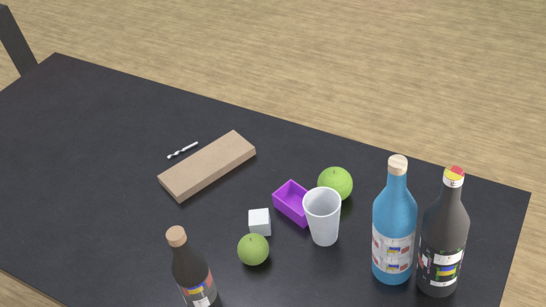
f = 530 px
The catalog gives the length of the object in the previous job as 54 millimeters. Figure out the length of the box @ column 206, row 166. 222 millimeters
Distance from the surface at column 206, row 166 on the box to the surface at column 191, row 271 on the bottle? 389 millimeters
